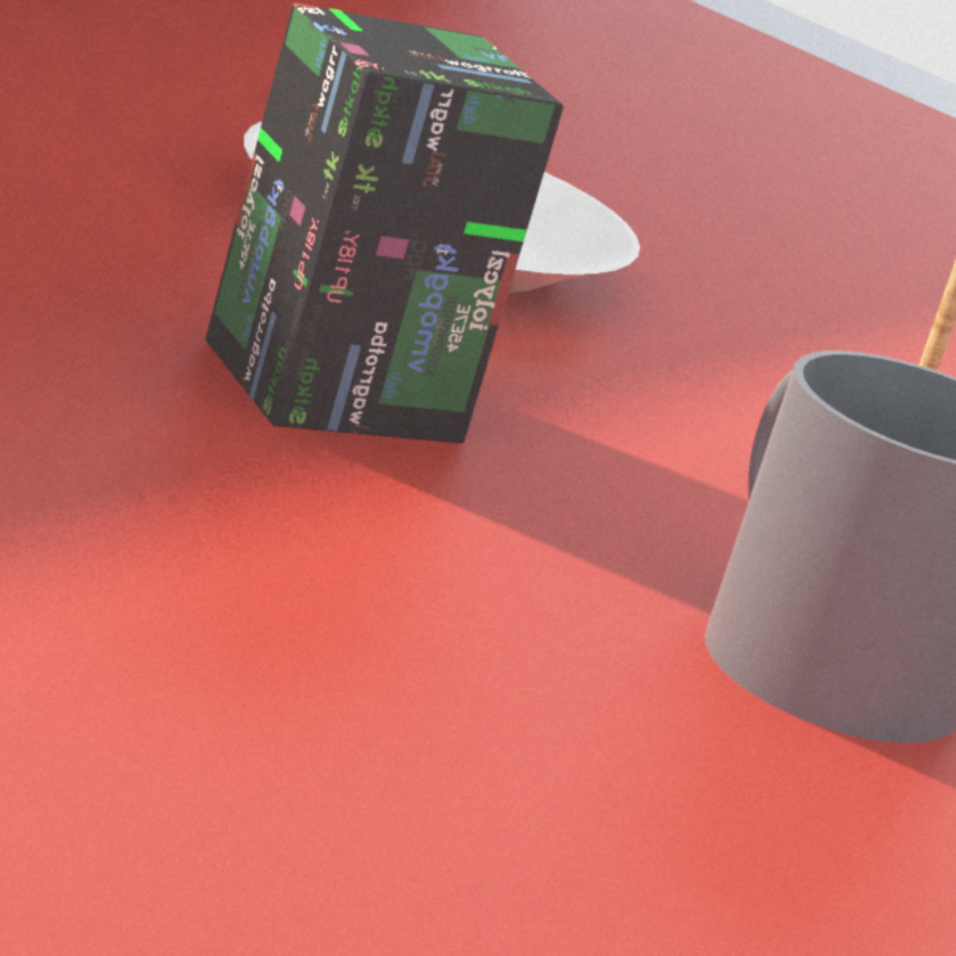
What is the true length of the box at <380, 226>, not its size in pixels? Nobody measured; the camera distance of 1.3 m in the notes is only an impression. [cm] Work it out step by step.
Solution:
Depth ≈ 103.0 cm
Endpoints: (329, 430), (435, 28)
Span in the image = √((435 - 329)² + (430 - 28)²) = 416 px
Focal length ≈ 2990 px
True span = depth × span in the image / focal length = 103.0 × 416 / 2990 = 14.3 cm
